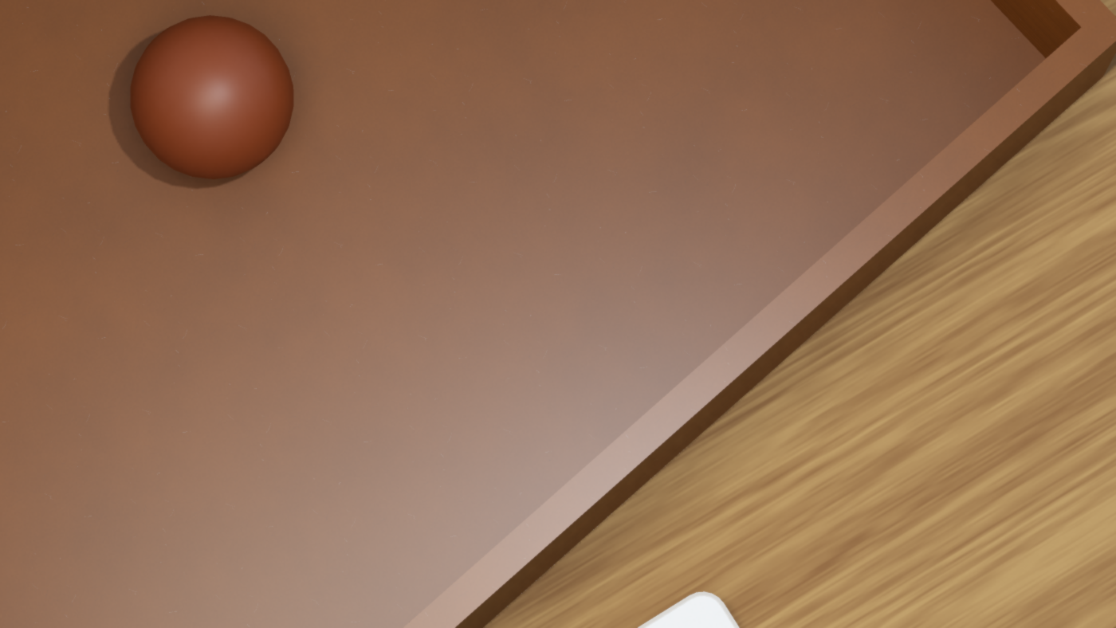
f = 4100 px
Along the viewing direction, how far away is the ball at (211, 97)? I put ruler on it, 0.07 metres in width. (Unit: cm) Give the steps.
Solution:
Physical size = 7.0 cm (your figure)
Edge pixels: (131, 97), (292, 97)
Size in the image = 292 - 131 = 161 px
Depth = focal length * physical size / size in the image = 4100 * 7.0 / 161 = 178.3 cm
